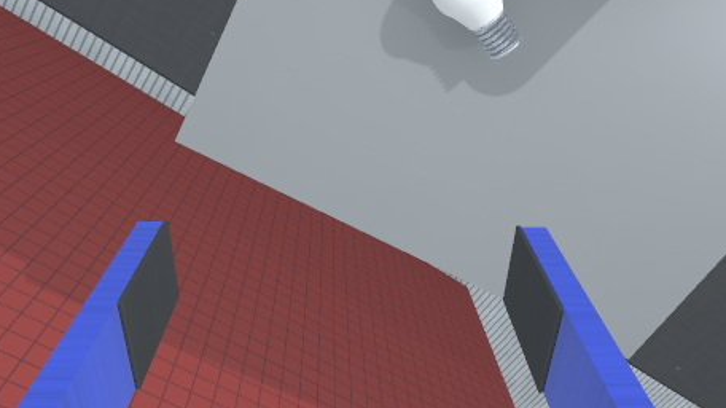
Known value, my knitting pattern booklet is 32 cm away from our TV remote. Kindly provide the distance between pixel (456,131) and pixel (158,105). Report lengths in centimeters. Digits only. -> 93.3
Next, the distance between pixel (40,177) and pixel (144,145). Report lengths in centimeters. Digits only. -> 24.4
